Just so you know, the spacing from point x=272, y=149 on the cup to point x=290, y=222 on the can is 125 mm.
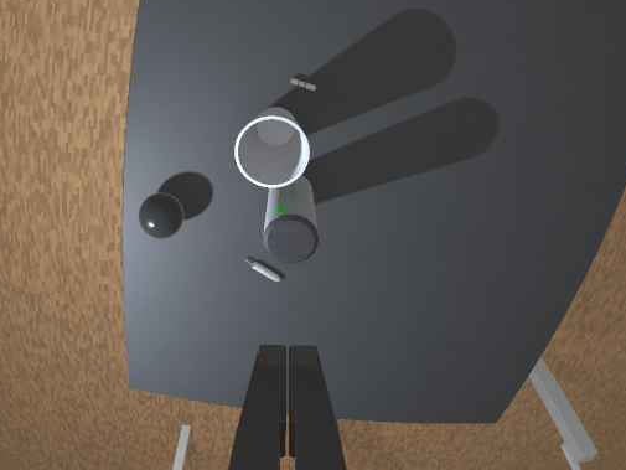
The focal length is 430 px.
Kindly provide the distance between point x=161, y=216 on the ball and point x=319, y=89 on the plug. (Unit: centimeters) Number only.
23
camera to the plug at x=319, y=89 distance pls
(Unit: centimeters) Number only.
45.6
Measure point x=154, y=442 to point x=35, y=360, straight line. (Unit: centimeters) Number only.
78.3
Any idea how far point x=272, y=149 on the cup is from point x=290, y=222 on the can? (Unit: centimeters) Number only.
12.5
